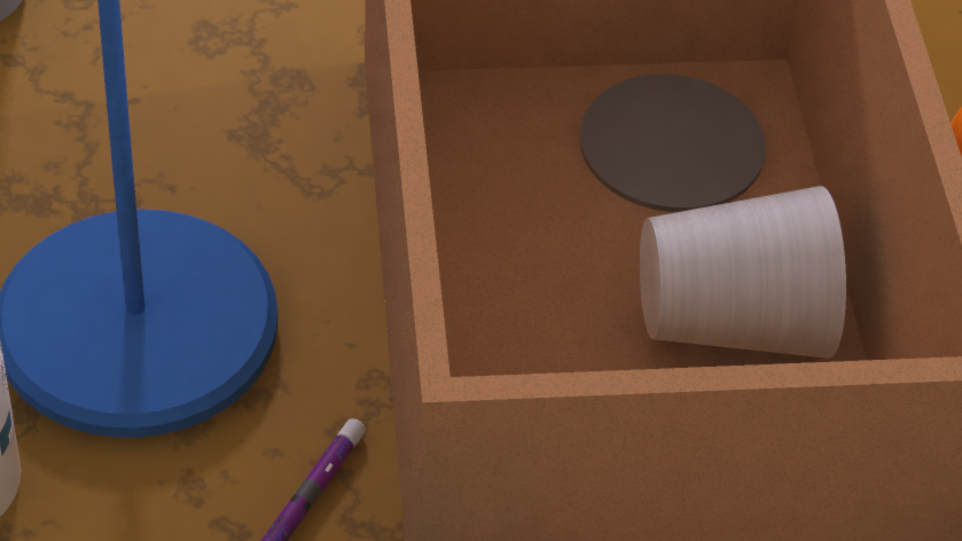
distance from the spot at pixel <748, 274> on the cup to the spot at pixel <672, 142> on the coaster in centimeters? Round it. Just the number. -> 17
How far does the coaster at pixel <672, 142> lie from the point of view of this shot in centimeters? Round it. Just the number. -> 129
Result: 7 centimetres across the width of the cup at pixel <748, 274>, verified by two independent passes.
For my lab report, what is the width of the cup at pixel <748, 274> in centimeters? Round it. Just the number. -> 7
